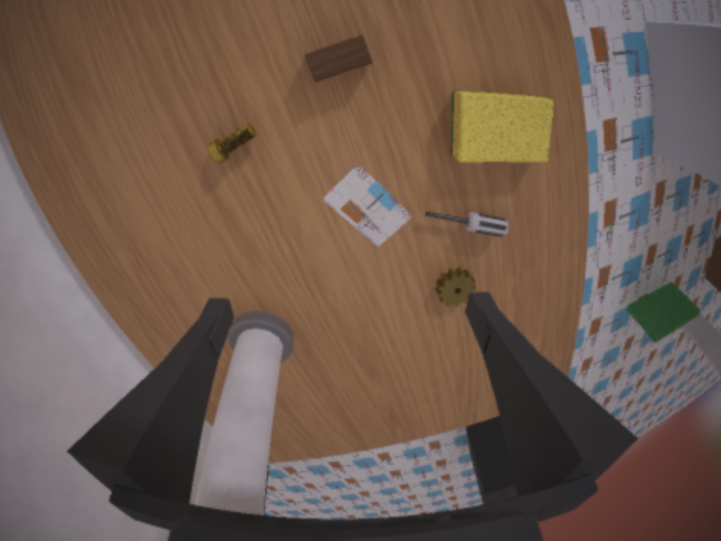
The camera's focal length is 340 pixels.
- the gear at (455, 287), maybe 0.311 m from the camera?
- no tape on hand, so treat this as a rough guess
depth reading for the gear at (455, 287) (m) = 0.416
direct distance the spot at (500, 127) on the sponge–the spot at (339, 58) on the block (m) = 0.167
